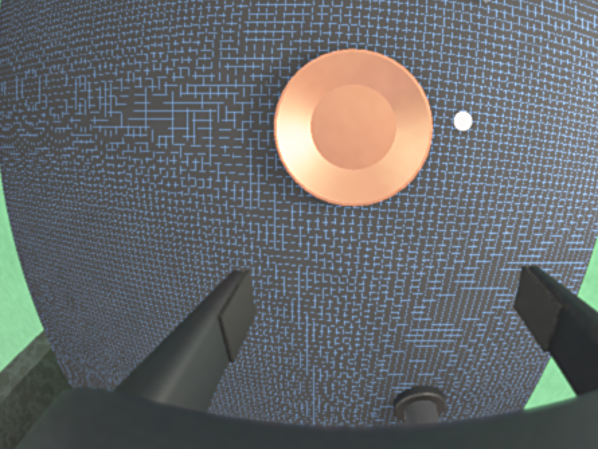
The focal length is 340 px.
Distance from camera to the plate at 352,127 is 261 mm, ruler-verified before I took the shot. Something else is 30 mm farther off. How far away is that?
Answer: 291 mm
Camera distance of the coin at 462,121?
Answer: about 245 mm
